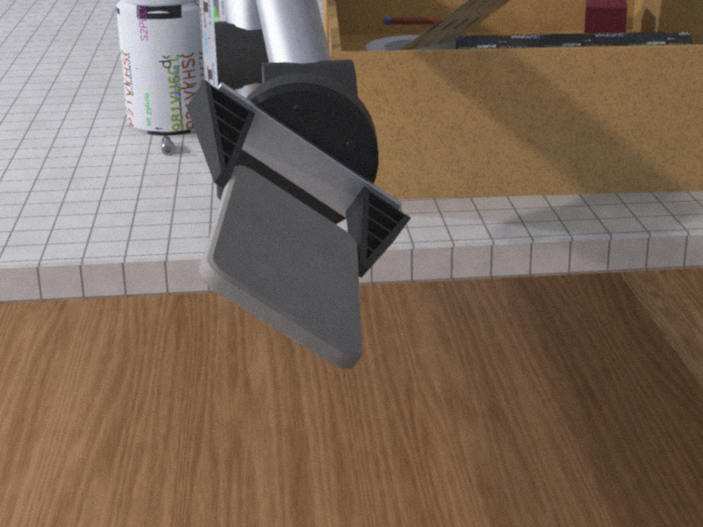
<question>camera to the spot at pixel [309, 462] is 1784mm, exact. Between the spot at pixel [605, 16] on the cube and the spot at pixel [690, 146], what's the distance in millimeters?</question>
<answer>approximately 497mm</answer>
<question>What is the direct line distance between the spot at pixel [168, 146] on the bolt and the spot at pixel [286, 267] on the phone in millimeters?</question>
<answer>approximately 633mm</answer>
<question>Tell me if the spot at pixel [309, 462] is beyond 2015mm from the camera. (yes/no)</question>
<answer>no</answer>
